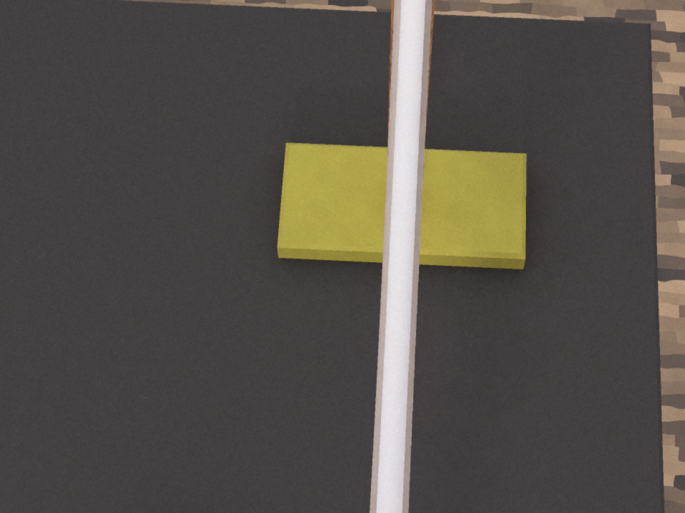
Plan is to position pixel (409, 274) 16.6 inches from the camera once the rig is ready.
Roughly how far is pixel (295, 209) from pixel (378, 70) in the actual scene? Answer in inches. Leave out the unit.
3.7

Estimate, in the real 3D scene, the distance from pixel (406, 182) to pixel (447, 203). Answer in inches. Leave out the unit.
12.8

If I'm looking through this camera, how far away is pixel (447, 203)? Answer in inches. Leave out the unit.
29.2

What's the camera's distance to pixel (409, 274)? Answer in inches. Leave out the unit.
16.4

